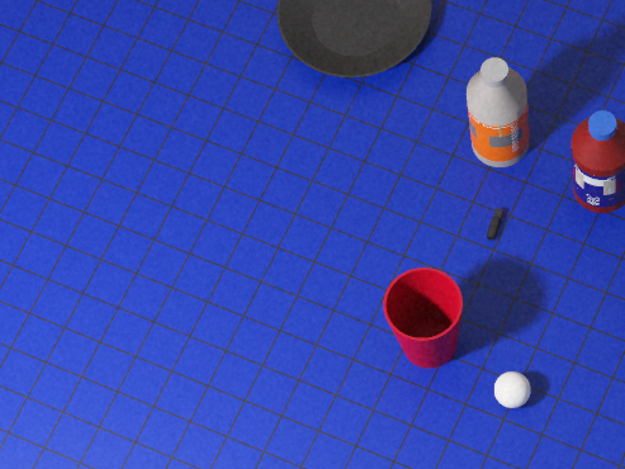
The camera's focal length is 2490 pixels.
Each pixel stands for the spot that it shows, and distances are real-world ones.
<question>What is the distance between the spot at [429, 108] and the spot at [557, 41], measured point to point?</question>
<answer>About 0.17 m apart.</answer>
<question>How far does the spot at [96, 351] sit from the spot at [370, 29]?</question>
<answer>Roughly 0.5 m.</answer>
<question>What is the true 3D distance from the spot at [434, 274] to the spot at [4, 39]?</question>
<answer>It comes to 0.64 m.</answer>
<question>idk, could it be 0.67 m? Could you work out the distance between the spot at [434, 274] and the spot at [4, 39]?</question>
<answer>My estimate is 0.64 m.</answer>
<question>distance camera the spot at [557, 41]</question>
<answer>That's 2.89 m.</answer>
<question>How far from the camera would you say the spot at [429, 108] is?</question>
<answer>Roughly 2.88 m.</answer>
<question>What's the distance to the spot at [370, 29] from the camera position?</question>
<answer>It's 2.92 m away.</answer>
